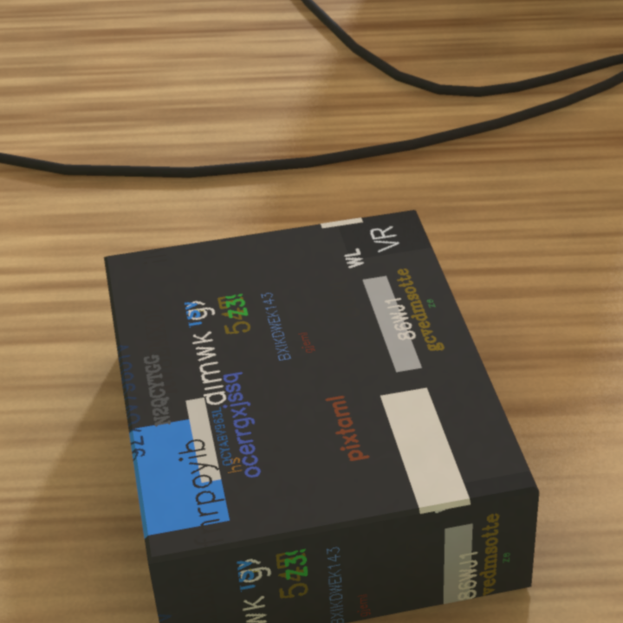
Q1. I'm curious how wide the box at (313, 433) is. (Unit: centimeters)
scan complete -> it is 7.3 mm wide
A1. About 7.3 centimeters, going by the photo. Is 7.3 mm a typo?

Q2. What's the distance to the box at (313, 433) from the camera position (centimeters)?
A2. About 27.5 centimeters

